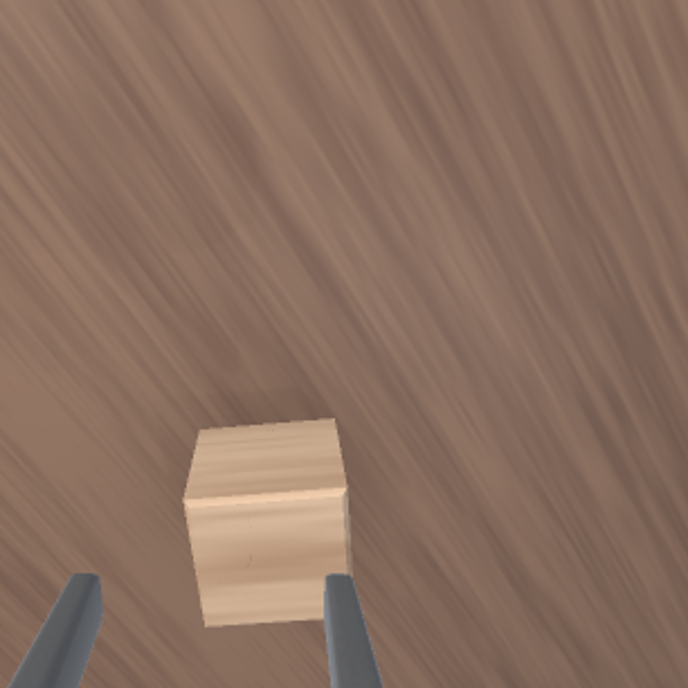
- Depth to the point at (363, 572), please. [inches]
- 7.2 inches
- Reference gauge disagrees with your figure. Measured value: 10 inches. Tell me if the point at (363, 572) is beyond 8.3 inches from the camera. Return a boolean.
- true
